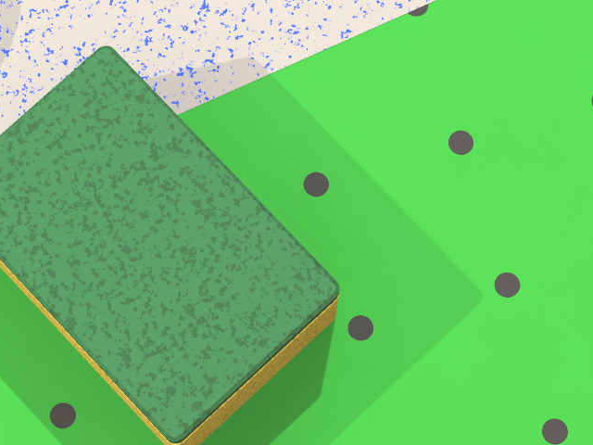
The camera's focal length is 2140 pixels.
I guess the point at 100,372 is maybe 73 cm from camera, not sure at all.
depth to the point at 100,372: 56 cm
